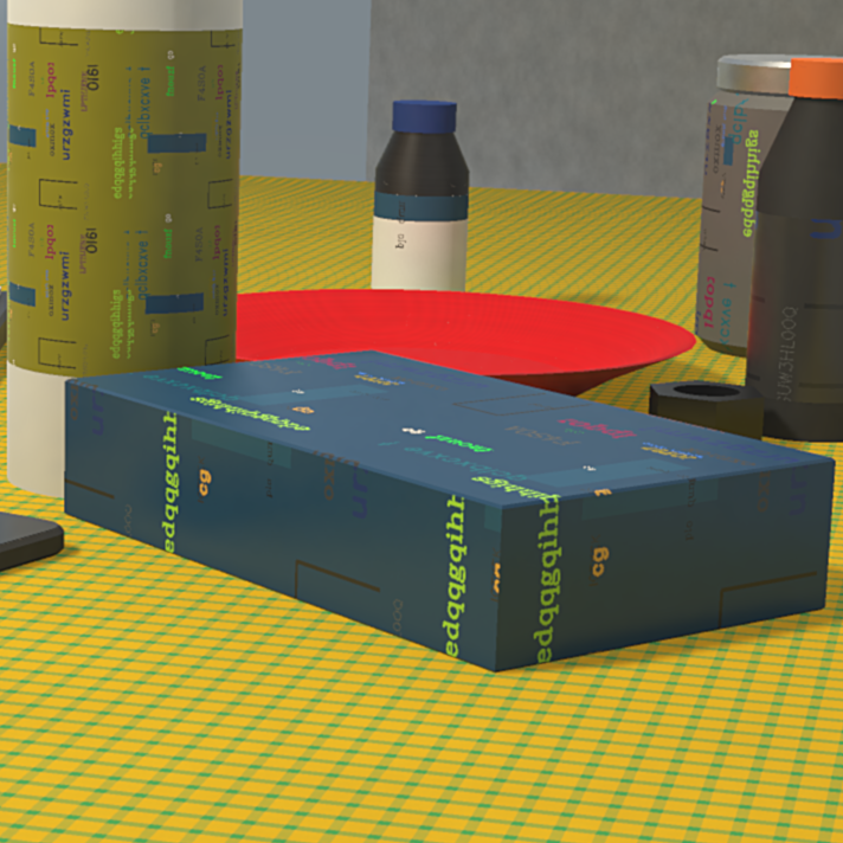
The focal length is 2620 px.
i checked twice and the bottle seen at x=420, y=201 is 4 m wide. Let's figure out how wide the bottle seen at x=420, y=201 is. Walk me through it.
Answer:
4 m can't be right, so I'll go by the picture.
Distance from the camera ~ 122.3 cm
Edge pixels: (374, 193), (467, 196)
Apparent size = sqrt((467 - 374)**2 + (196 - 193)**2) = 93 px
Physical size = distance from the camera * apparent size / focal length = 122.3 * 93 / 2620 = 4.3 cm
